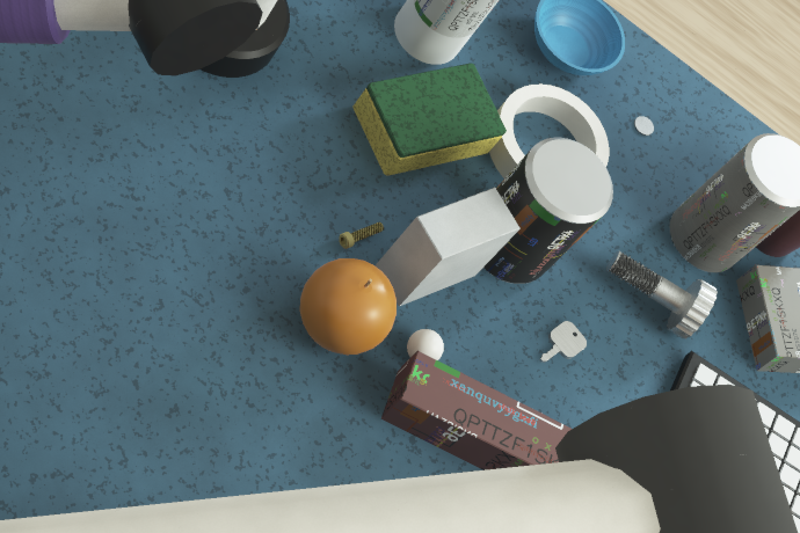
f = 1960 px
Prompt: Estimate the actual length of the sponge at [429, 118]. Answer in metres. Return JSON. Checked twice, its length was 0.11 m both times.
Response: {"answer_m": 0.11}

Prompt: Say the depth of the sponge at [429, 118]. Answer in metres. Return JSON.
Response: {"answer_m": 1.55}

